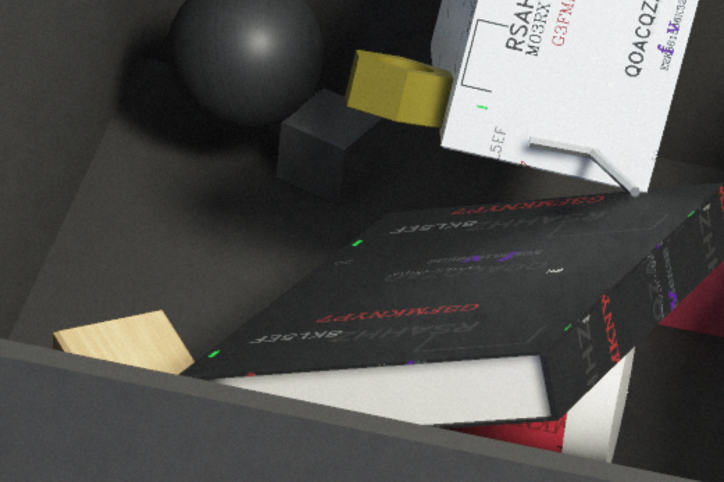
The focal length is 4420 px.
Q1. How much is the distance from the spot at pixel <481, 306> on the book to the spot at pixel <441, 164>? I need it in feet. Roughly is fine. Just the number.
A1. 1

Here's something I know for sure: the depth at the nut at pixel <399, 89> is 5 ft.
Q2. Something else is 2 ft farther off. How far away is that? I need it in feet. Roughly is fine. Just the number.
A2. 7

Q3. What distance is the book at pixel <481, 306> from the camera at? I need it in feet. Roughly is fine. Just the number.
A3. 5

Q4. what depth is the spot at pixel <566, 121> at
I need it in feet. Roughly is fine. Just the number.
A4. 5

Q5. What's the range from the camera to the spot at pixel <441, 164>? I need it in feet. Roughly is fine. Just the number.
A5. 6

